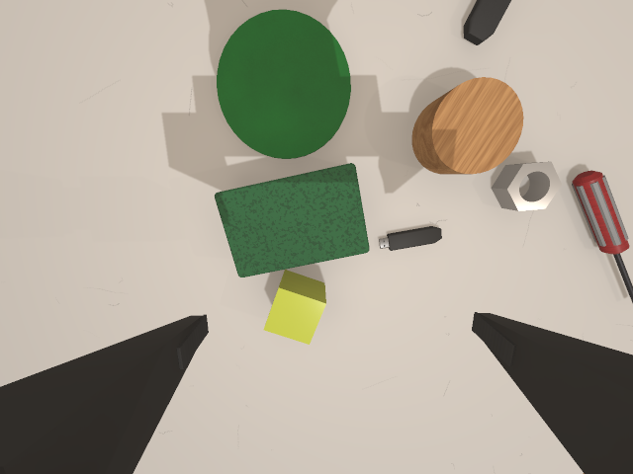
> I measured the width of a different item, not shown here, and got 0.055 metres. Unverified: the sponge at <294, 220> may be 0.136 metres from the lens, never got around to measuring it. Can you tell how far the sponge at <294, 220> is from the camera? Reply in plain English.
The scene depth at the sponge at <294, 220> is 0.16 metres.
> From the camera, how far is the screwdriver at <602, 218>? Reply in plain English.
Relative to the camera, the screwdriver at <602, 218> sits at a depth of 0.182 metres.
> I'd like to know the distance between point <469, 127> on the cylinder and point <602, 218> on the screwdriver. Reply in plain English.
Taking depth into account, point <469, 127> on the cylinder and point <602, 218> on the screwdriver are 0.13 metres apart.
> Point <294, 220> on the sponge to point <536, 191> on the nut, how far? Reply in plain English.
The direct distance between point <294, 220> on the sponge and point <536, 191> on the nut works out to 0.176 metres.
